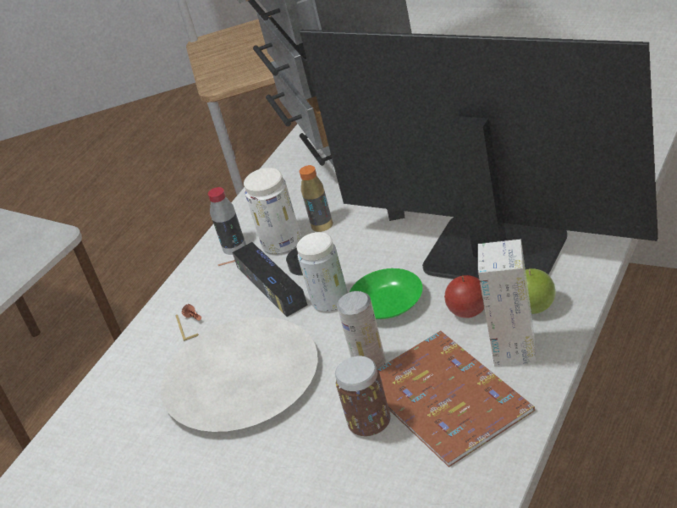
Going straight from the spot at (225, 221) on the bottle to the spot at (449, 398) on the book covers 2 feet.
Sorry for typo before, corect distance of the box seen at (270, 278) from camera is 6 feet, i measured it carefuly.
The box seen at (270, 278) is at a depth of 6 feet.
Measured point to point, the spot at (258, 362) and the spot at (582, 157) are 2 feet apart.
